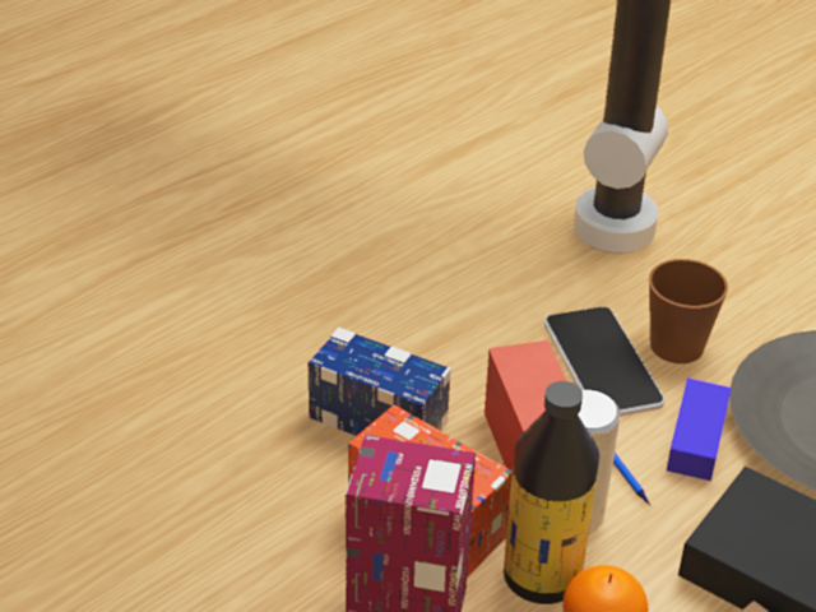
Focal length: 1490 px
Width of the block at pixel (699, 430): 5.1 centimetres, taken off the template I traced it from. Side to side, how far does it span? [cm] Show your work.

Physical span ≈ 5.1 cm (from the question)
No estimate is needed, so the answer is 5.1 cm.
